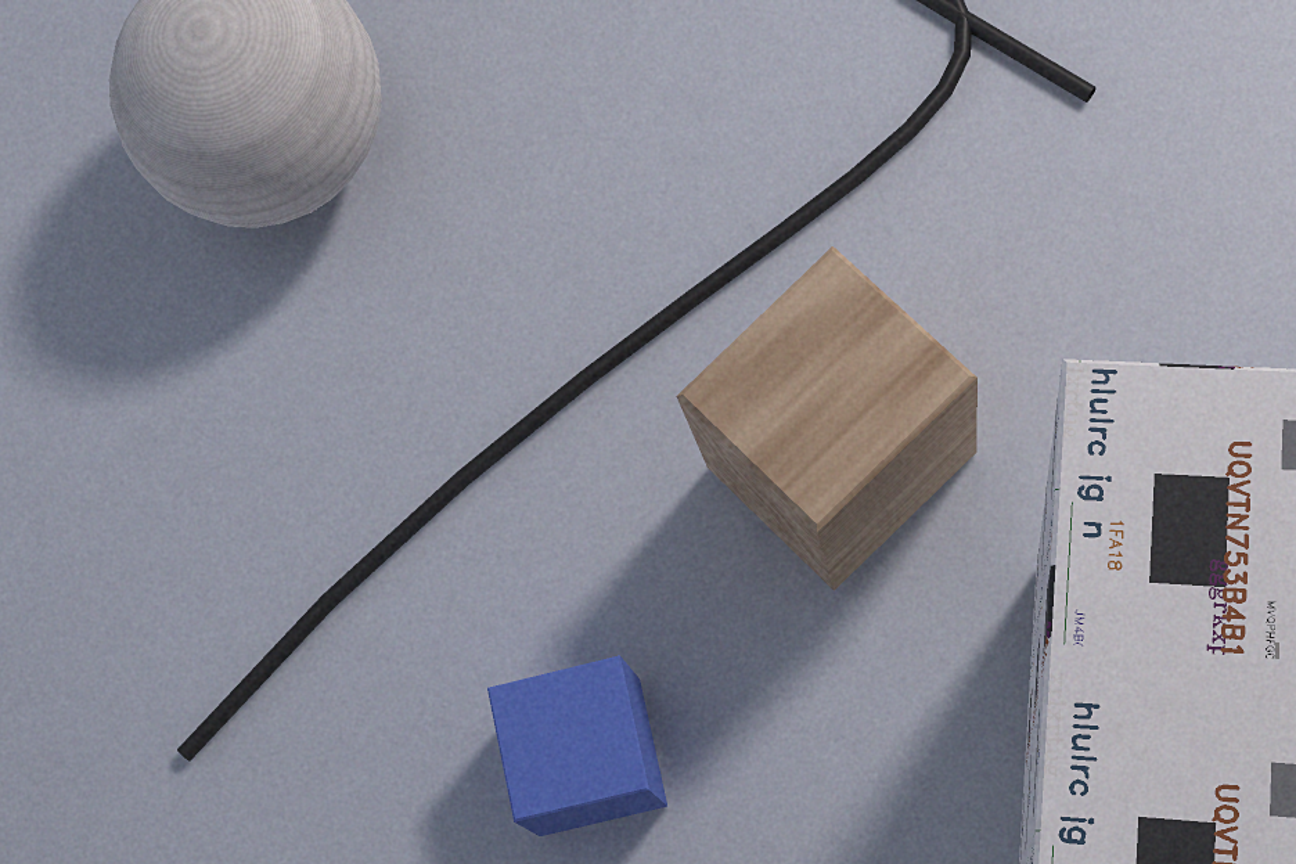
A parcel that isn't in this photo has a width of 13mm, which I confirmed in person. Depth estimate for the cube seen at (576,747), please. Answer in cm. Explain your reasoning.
Actual size ≈ 3.4 cm
Opposite edges: (503, 764), (650, 729)
Size in pixels = √((650 - 503)² + (764 - 729)²) = 151 px
Focal length ≈ 2150 px
Depth = focal length × actual size / size in pixels = 2150 × 3.4 / 151 = 48.4 cm
